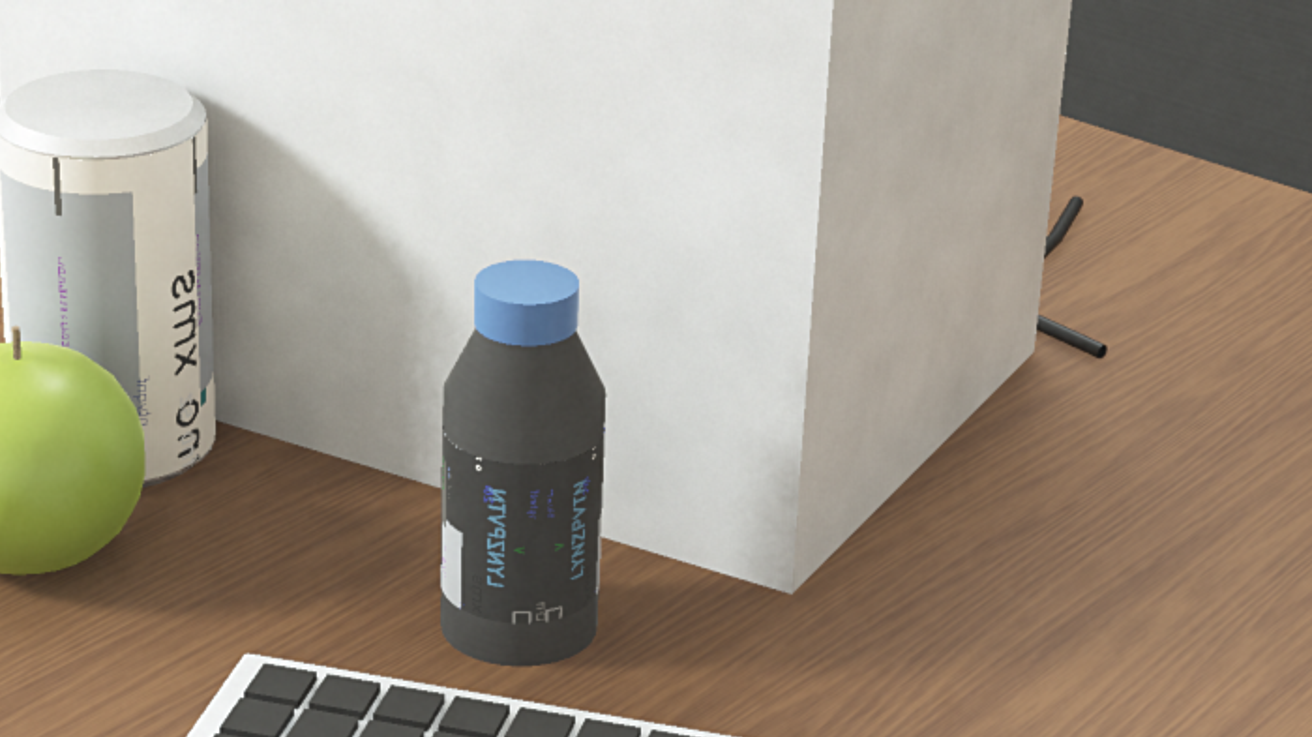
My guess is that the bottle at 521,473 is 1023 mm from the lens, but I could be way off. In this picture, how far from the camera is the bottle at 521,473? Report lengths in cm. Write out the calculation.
Real span ~ 4.6 cm
Endpoints: (444, 461), (603, 463)
Apparent span = sqrt((603 - 444)**2 + (463 - 461)**2) = 159 px
Focal length ~ 3180 px
Depth = focal length * real span / apparent span = 3180 * 4.6 / 159 = 92.0 cm
